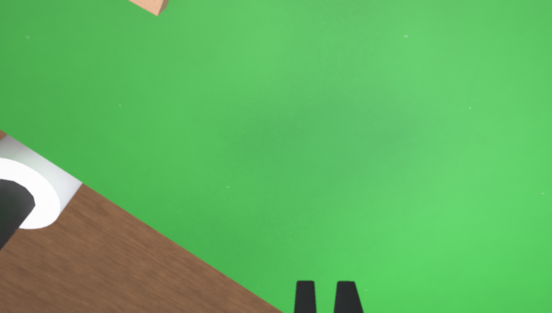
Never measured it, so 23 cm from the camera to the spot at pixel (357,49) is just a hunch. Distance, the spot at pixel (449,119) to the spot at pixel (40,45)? 34.3 cm
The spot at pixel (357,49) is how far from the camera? 31.7 cm
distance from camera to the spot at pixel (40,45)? 33.1 cm
